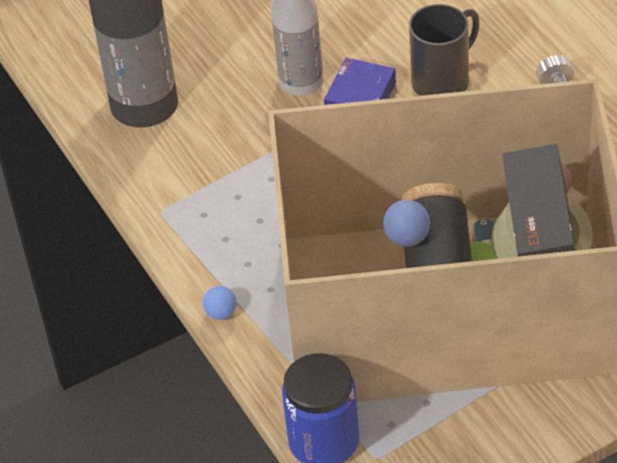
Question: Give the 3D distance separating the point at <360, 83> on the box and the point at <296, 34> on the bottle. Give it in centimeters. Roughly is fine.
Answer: 11 centimeters

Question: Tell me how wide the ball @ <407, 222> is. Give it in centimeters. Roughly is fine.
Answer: 5 centimeters

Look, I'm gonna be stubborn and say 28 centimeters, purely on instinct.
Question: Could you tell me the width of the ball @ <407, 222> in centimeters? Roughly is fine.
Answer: 5 centimeters

